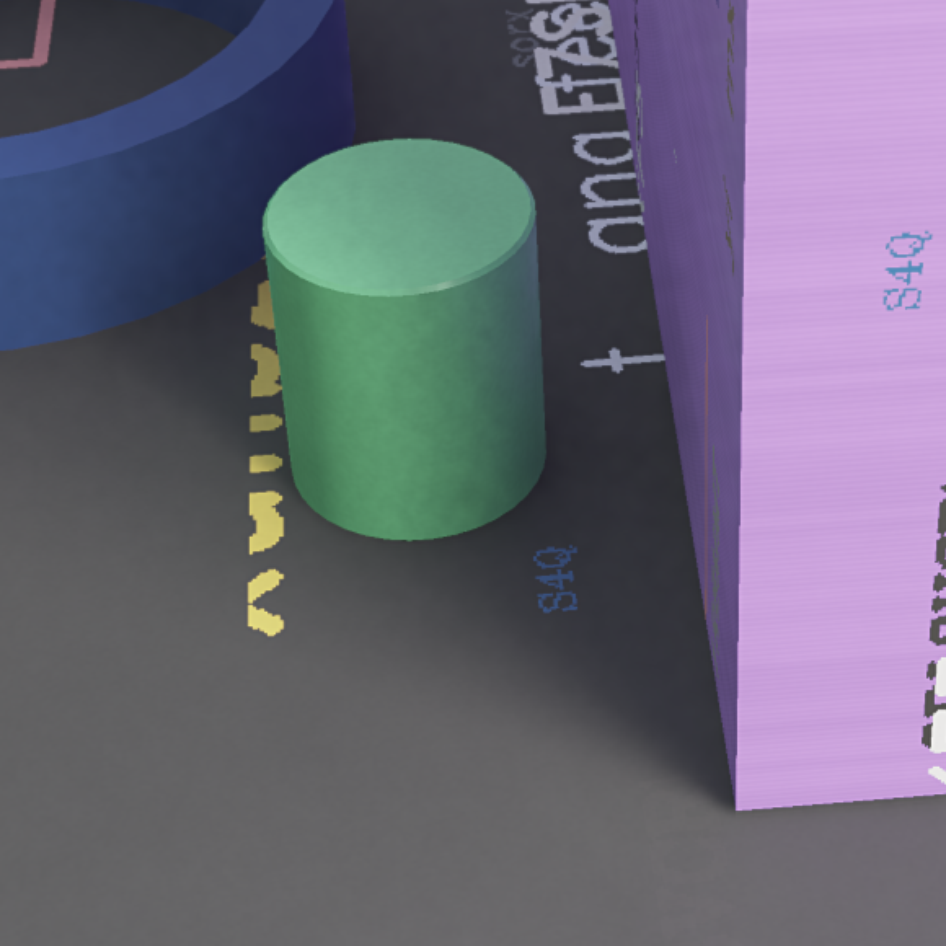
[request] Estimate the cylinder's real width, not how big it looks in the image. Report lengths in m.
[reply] Roughly 0.027 metres
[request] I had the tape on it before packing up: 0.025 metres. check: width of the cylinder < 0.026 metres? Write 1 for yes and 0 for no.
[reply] 1
